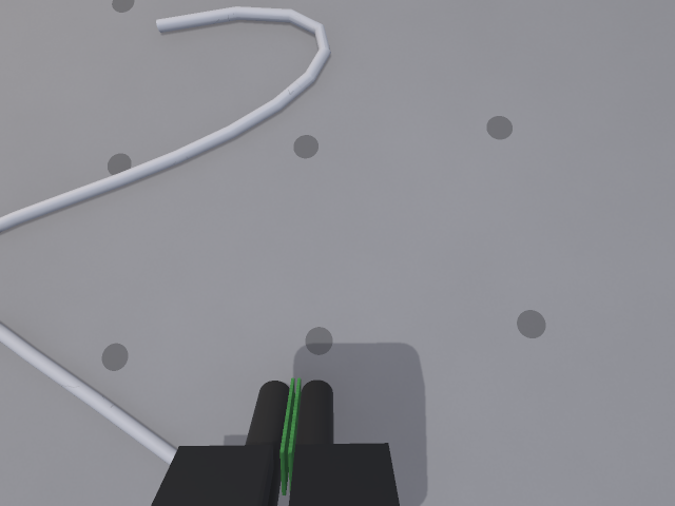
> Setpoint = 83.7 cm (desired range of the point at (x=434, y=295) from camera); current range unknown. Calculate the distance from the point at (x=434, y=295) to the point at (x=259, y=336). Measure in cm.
5.1 centimetres.
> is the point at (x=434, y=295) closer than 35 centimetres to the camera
Yep.
